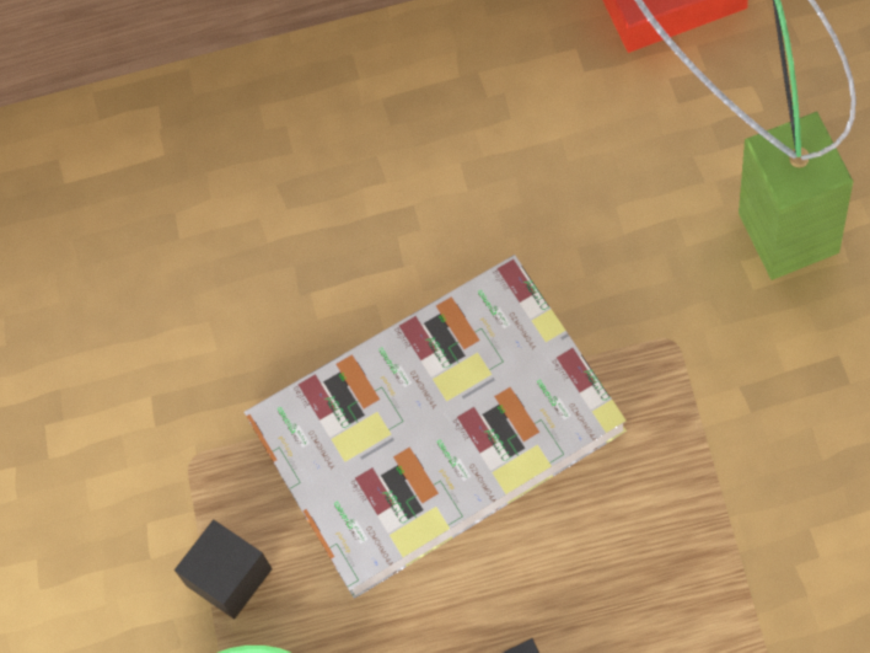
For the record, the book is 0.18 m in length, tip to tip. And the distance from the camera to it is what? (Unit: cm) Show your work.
Actual size ≈ 18.0 cm (given)
Edges: (299, 505), (572, 341)
Size in pixels = √((572 - 299)² + (505 - 341)²) = 318 px
Focal length ≈ 2140 px
Distance = focal length × actual size / size in pixels = 2140 × 18.0 / 318 = 121.1 cm
